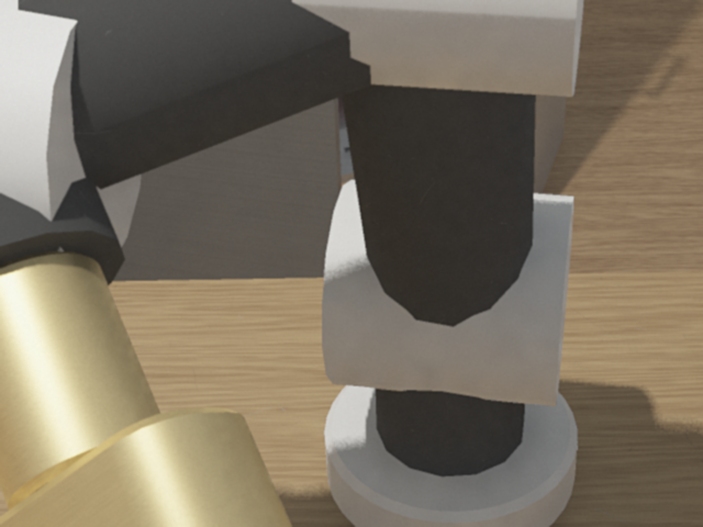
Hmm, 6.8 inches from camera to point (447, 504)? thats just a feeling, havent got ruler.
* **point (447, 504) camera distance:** 28.5 inches
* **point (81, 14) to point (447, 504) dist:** 13.4 inches
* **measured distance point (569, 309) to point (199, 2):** 18.6 inches
